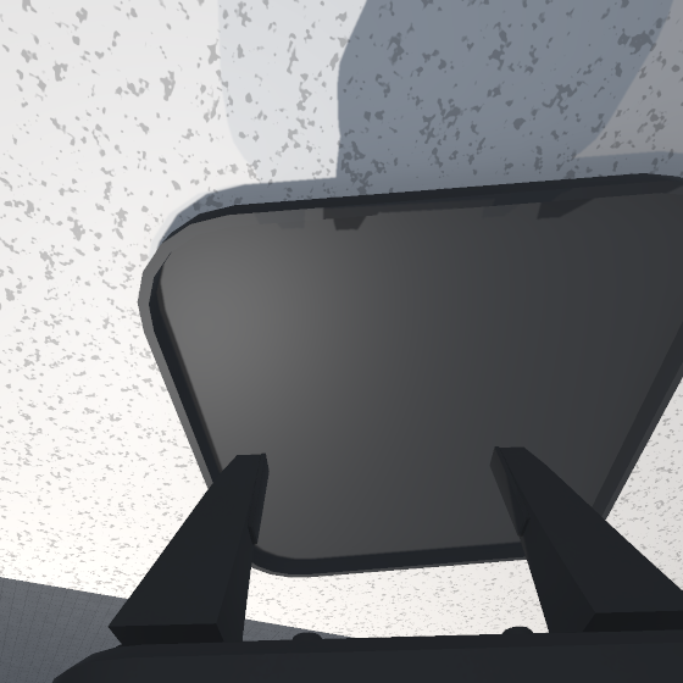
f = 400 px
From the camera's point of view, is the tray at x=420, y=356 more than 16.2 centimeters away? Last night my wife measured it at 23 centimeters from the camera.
Yep

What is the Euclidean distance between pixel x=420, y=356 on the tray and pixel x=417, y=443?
7.3 centimeters

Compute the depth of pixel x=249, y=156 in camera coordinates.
17 centimeters

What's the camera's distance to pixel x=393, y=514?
31.7 centimeters

